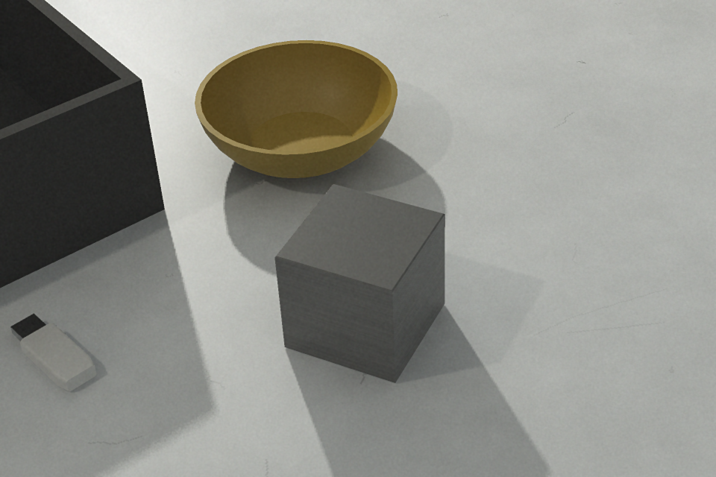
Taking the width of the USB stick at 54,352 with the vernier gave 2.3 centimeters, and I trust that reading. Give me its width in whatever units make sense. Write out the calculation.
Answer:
True size = 2.3 cm, as given
There's nothing to calculate: the width is 2.3 cm.
